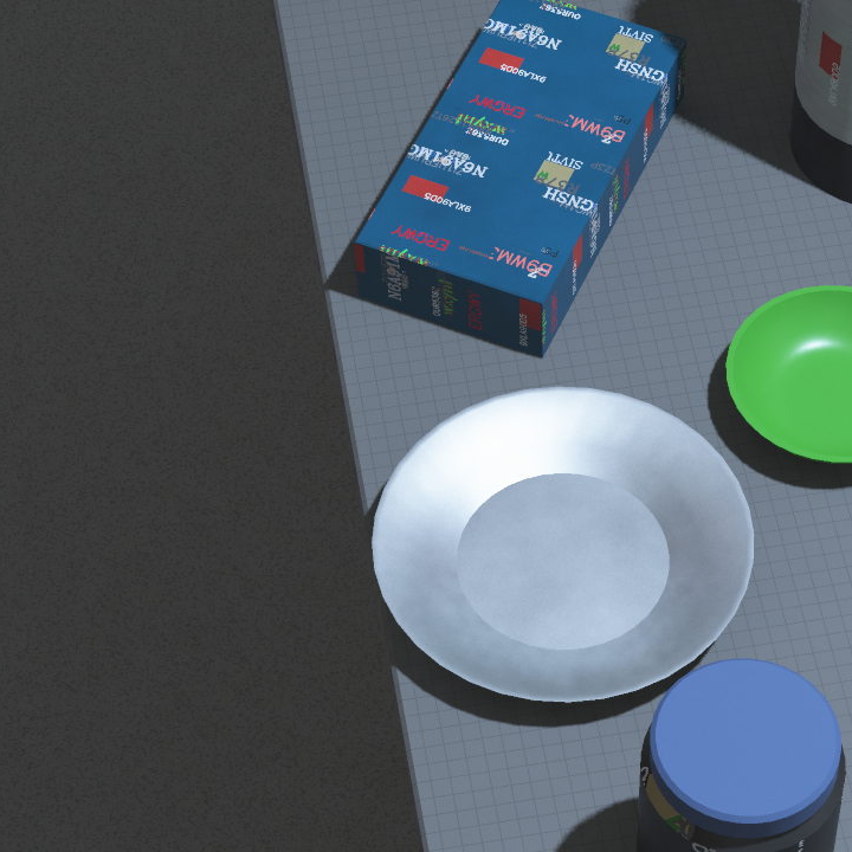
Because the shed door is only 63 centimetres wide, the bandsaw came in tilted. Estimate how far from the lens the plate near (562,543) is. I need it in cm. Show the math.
Real span ≈ 16.2 cm
Opposite edges: (372, 544), (753, 544)
Span in the image = 753 - 372 = 381 px
Focal length ≈ 3010 px
Depth = focal length · real span / span in the image = 3010 · 16.2 / 381 = 128.0 cm
